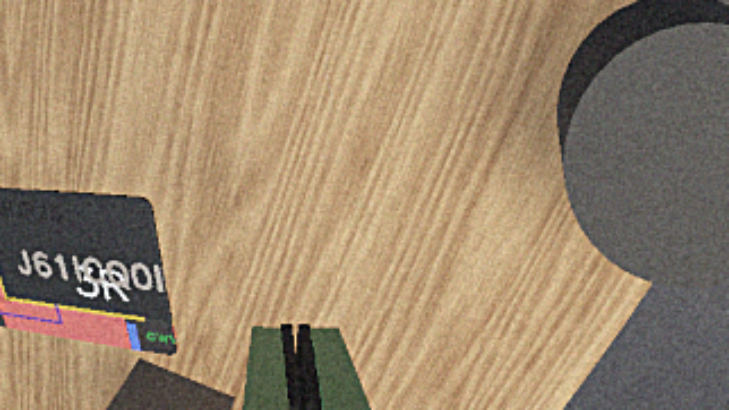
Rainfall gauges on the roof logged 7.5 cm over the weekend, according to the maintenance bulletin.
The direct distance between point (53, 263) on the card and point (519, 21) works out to 14.7 cm.
